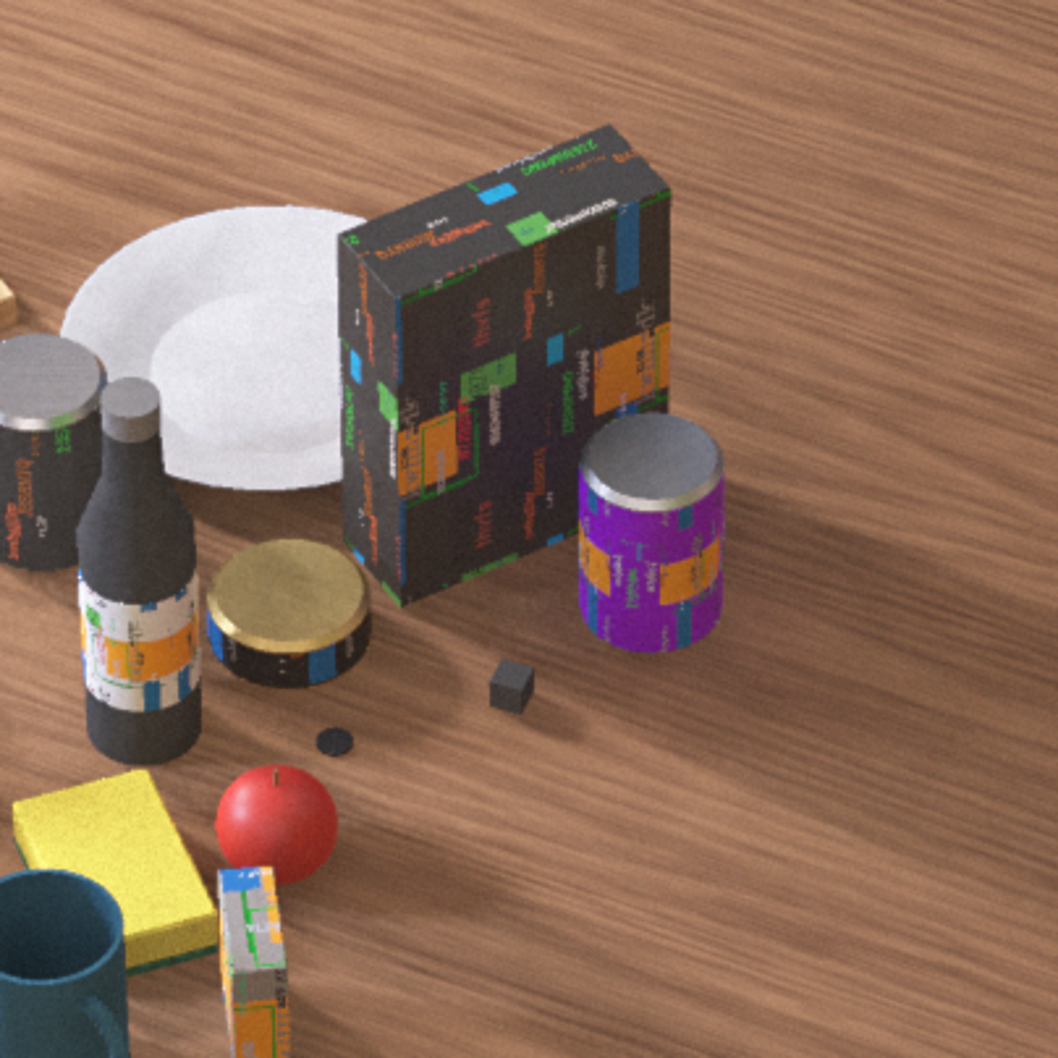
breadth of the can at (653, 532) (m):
0.07
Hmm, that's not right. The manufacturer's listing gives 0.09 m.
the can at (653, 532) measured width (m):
0.09
